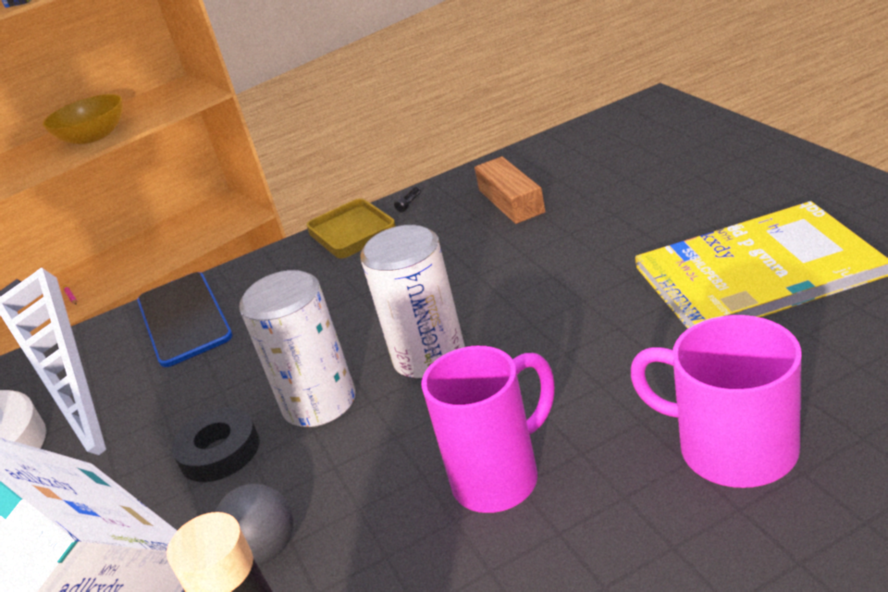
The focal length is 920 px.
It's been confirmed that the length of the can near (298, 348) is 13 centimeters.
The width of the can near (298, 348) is 6 centimeters.
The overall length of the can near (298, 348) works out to 13 centimeters.
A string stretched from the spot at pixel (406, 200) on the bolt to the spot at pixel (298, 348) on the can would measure 37 centimeters.
